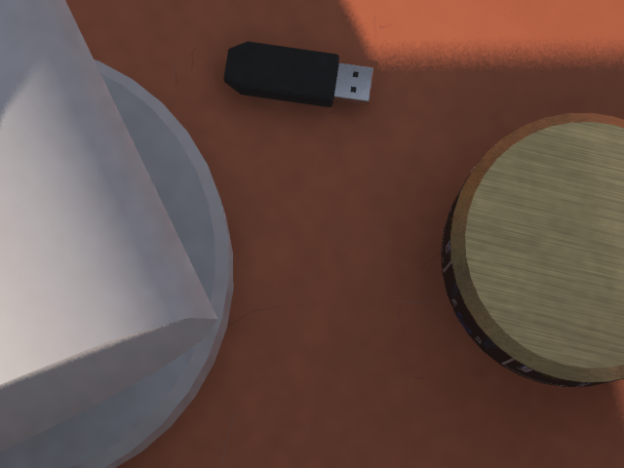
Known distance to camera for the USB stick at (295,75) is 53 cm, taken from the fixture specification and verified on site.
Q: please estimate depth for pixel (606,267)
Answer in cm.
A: About 48.6 cm.
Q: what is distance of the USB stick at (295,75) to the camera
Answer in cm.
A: 53 cm.
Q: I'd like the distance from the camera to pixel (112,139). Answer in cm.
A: About 34.2 cm.
